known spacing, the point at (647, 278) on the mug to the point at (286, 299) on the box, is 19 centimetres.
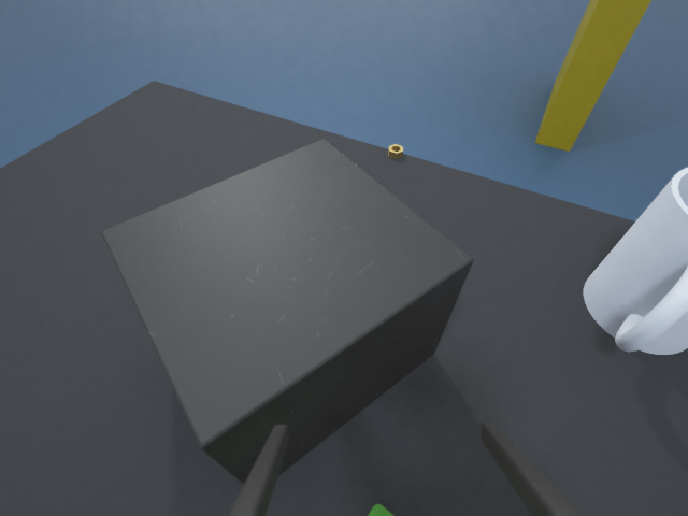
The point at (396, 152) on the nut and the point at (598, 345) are 21 centimetres apart.
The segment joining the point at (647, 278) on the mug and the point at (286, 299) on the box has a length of 19 centimetres.
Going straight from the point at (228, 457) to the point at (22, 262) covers 24 centimetres.
